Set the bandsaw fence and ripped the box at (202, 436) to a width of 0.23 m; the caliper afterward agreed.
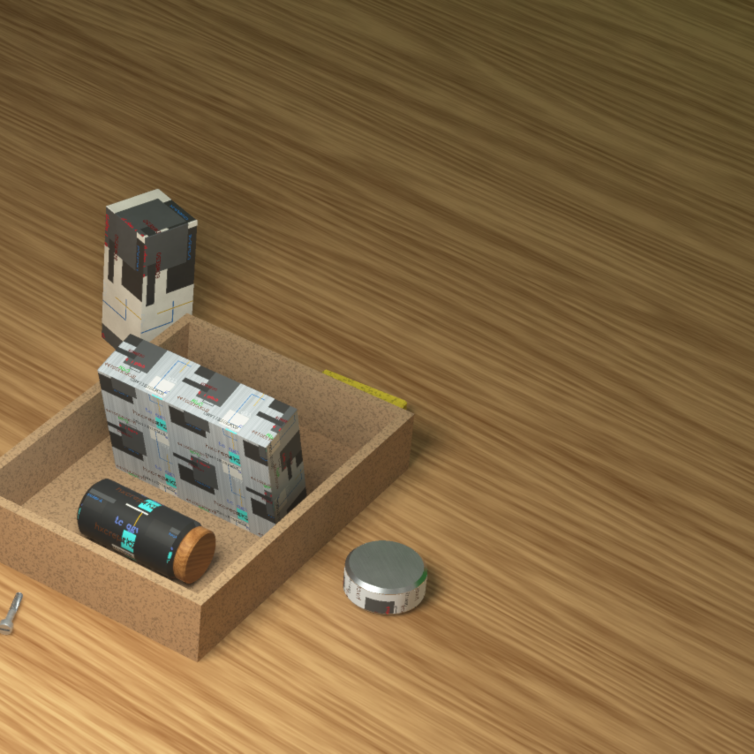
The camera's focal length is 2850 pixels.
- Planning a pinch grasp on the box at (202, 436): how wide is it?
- 0.23 m
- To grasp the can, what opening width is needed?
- approximately 0.08 m
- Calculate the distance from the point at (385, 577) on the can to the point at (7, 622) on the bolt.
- approximately 0.38 m
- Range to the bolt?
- approximately 2.8 m
